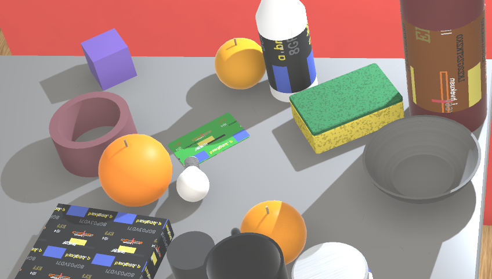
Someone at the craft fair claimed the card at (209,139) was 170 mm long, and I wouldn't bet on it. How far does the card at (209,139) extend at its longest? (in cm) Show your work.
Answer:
Distance ~ 124.1 cm
Edges: (177, 157), (239, 124)
Span in pixels = sqrt((239 - 177)**2 + (157 - 124)**2) = 70 px
Focal length ~ 1050 px
Real span = distance * span in pixels / focal length = 124.1 * 70 / 1050 = 8.3 cm
